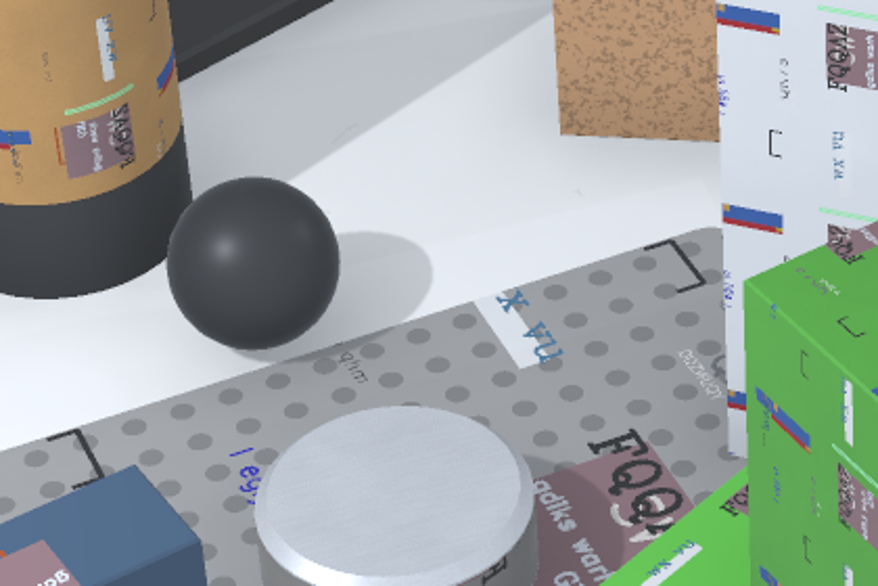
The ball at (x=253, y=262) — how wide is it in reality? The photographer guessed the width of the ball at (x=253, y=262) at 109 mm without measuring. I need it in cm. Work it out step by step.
Distance from the camera ≈ 127.5 cm
Edge pixels: (166, 263), (339, 263)
Apparent size = 339 - 166 = 173 px
Focal length ≈ 3930 px
Physical size = distance from the camera · apparent size / focal length = 127.5 · 173 / 3930 = 5.6 cm
